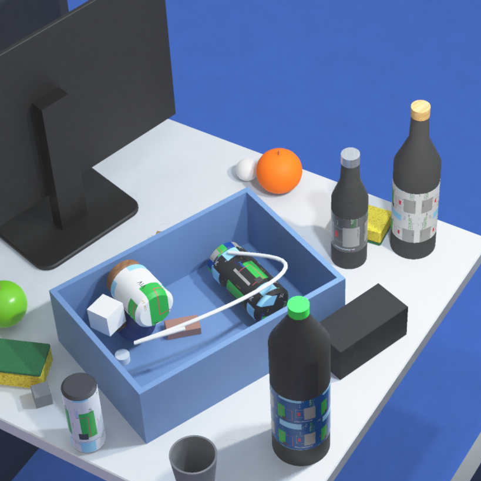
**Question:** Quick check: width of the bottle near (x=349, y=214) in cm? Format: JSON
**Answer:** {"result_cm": 6}

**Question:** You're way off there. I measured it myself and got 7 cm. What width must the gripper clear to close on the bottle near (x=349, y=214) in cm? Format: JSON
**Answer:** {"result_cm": 7}

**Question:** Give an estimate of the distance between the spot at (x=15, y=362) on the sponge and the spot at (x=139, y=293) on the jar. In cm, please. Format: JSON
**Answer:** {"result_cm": 28}

